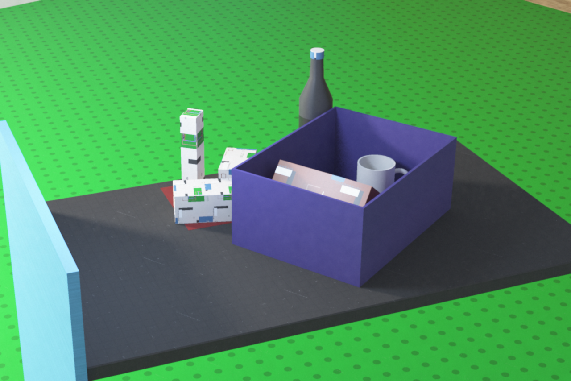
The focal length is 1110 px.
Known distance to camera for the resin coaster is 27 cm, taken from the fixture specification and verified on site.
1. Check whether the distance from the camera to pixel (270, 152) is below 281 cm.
yes
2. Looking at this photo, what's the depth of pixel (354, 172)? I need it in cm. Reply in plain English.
Somewhere near 252 cm.
